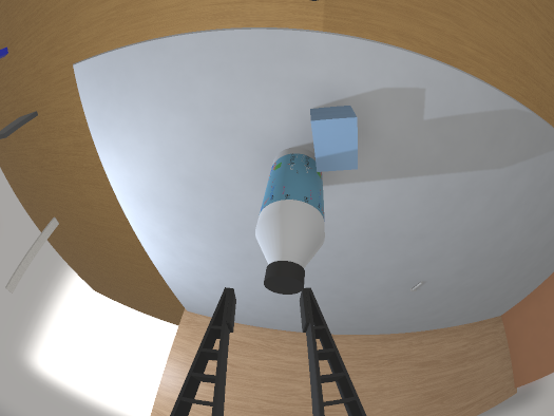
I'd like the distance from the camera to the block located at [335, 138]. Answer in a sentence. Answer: The block located at [335, 138] is at a depth of 0.2 m.
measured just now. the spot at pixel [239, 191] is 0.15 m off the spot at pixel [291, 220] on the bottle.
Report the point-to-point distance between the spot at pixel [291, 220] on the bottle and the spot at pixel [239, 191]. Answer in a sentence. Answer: The Euclidean distance from the spot at pixel [291, 220] on the bottle to the spot at pixel [239, 191] measures 0.15 m.
